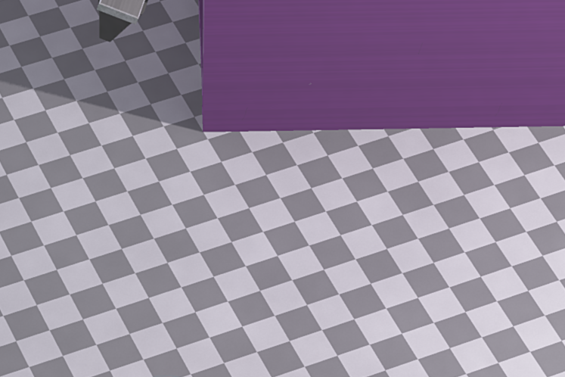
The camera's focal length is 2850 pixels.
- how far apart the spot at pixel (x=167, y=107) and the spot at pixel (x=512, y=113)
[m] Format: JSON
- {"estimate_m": 0.21}
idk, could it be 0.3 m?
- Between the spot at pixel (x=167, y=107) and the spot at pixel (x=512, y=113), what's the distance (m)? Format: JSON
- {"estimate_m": 0.21}
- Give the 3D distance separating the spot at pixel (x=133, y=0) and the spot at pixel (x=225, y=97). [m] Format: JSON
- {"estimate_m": 0.3}
